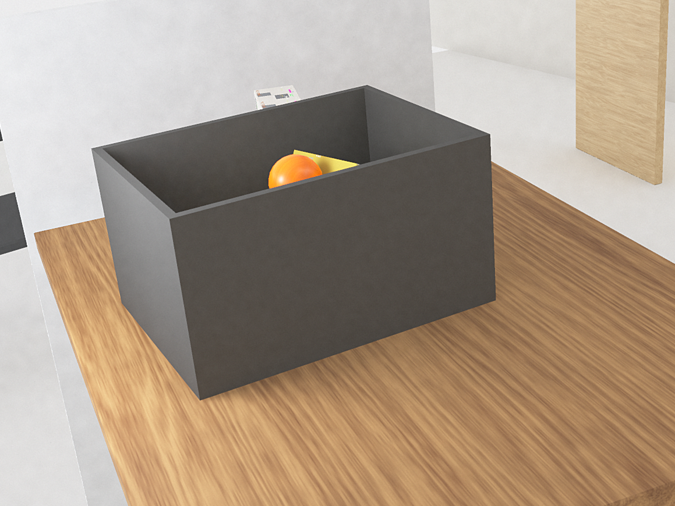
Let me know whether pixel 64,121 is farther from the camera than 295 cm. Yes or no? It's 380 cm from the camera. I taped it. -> Yes.
